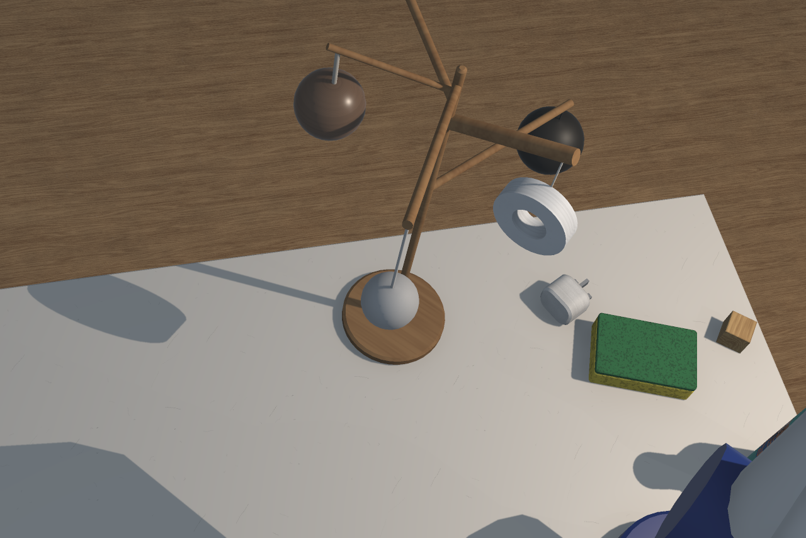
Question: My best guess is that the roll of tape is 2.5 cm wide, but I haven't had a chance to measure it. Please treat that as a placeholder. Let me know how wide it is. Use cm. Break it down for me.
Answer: Distance ≈ 87.7 cm
Edge pixels: (501, 190), (568, 241)
Apparent size = √((568 - 501)² + (241 - 190)²) = 84 px
Focal length ≈ 1100 px
Actual size = distance · apparent size / focal length = 87.7 · 84 / 1100 = 6.7 cm
